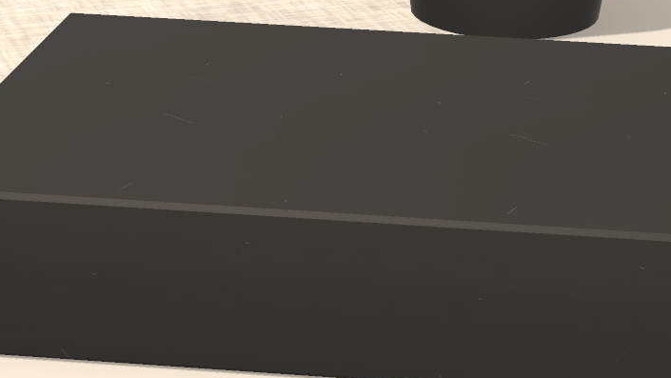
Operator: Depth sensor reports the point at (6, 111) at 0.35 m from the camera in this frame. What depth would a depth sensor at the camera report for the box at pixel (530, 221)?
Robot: 0.301 m
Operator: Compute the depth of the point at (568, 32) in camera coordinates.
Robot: 0.51 m
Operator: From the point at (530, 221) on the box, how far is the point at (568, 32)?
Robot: 0.218 m
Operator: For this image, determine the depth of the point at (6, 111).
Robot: 0.35 m
